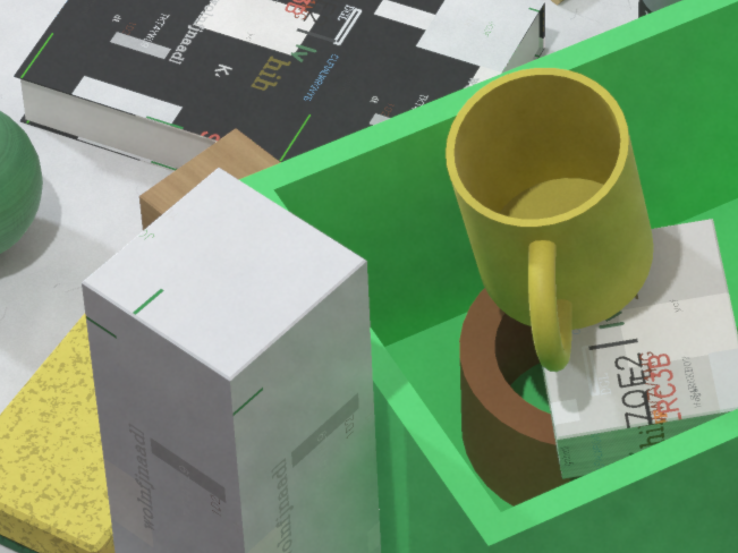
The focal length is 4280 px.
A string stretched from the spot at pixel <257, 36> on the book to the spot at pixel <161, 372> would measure 1.1 feet.
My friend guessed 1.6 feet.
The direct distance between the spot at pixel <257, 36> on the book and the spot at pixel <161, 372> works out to 1.1 feet.
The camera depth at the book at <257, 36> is 5.9 feet.
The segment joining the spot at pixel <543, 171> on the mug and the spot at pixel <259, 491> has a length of 0.7 feet.
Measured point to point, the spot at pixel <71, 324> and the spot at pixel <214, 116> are 0.4 feet apart.
